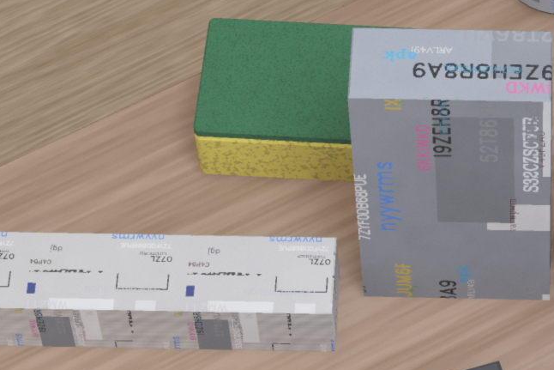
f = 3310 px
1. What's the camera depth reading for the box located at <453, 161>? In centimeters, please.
Close to 151cm.
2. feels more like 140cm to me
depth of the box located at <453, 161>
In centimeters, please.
It's 151cm away.
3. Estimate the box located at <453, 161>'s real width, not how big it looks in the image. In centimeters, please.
9cm, roughly.
